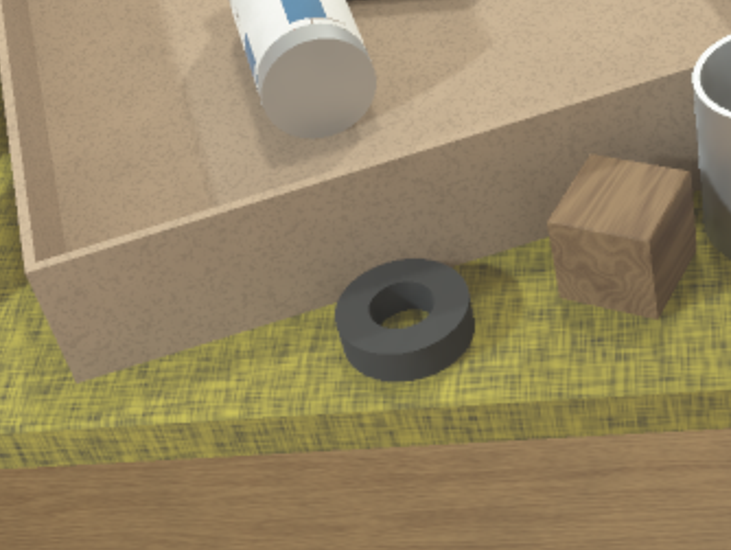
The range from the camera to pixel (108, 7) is 108.4 cm.
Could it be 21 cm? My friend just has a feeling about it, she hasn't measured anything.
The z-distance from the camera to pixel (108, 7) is 108.4 cm.
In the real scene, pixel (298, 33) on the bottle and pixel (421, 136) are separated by 8.6 cm, point to point.
